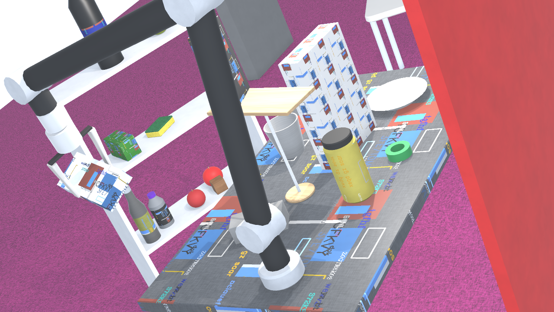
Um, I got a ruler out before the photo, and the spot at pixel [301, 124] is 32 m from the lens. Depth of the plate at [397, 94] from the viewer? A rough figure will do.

Roughly 2.1 m.

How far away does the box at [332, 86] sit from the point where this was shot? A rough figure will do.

Roughly 1.8 m.

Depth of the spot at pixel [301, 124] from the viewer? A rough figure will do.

32 m can't be right. It looks like about 2.1 m.

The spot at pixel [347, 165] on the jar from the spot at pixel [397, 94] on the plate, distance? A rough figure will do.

Roughly 0.5 m.

